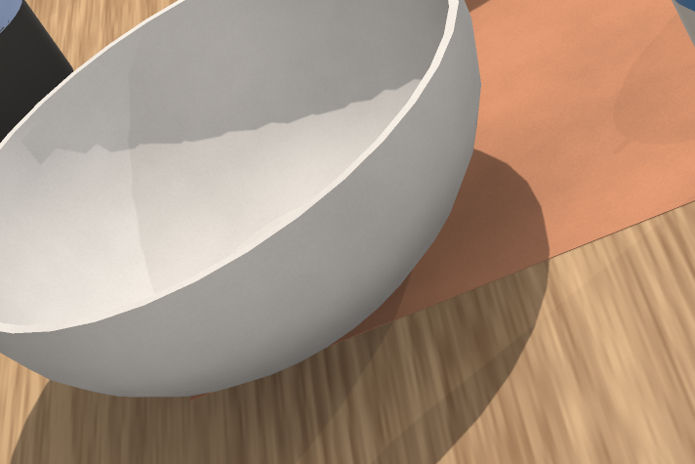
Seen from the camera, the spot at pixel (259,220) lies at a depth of 61.5cm.
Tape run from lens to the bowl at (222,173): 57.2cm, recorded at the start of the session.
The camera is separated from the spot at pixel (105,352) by 45cm.
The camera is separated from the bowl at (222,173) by 57.2cm.
